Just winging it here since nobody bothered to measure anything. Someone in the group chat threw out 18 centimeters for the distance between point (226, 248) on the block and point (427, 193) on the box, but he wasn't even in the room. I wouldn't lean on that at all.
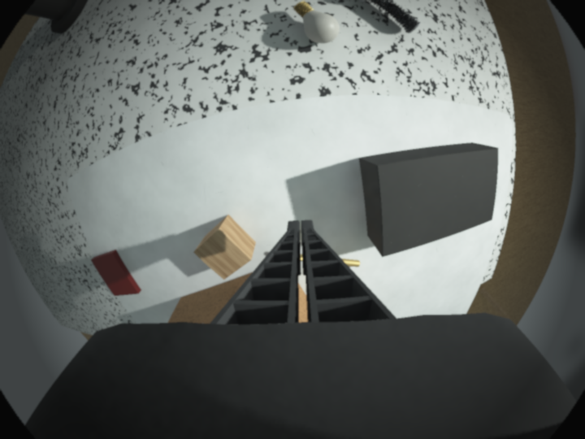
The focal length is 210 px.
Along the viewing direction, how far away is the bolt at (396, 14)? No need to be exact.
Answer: 11 centimeters, roughly.
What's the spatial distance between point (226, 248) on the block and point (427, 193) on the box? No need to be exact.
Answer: I'd say 19 centimeters.
